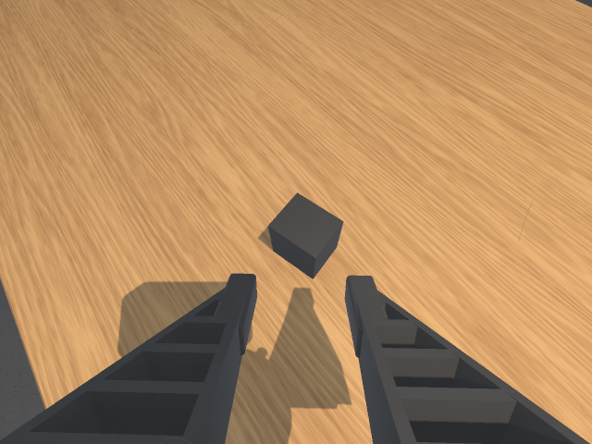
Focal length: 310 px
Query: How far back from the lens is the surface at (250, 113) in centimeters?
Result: 25.5
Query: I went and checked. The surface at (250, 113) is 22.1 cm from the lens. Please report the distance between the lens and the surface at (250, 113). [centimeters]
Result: 22.1
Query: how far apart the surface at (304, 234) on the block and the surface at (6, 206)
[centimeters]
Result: 18.5
